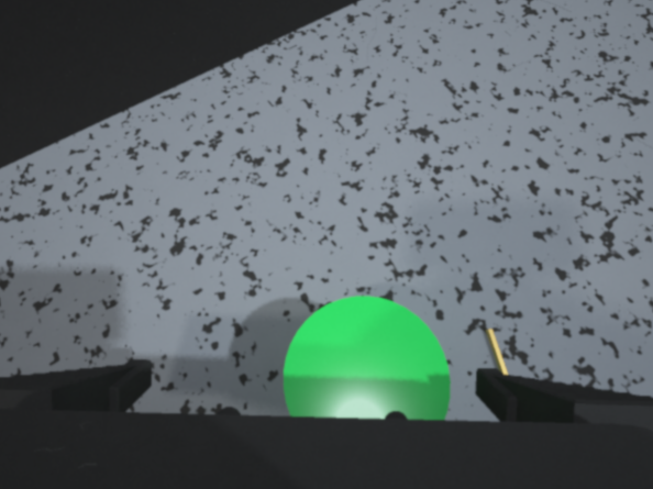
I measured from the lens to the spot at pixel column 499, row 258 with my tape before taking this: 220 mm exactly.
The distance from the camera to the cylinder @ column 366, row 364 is 151 mm.
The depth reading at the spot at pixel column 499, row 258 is 220 mm.
